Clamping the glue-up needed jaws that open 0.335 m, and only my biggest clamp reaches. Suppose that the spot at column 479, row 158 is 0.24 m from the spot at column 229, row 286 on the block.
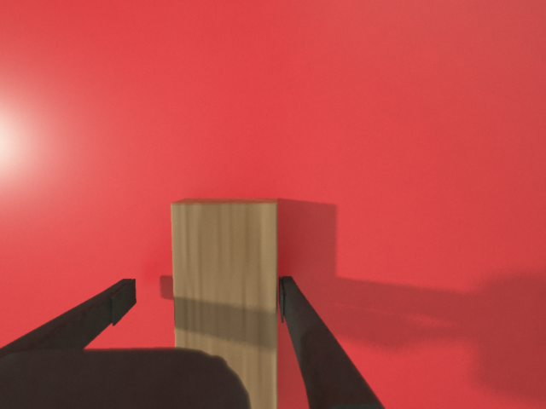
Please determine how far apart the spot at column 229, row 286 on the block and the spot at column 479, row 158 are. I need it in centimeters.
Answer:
24 cm
